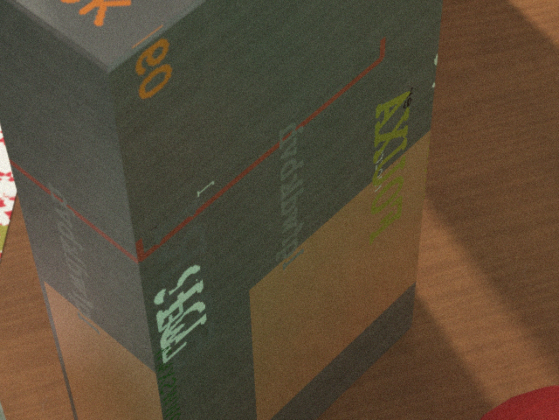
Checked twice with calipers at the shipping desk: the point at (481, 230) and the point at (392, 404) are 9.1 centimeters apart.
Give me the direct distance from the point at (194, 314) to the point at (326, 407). 13.9 centimeters
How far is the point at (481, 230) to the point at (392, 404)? 9.1 centimeters
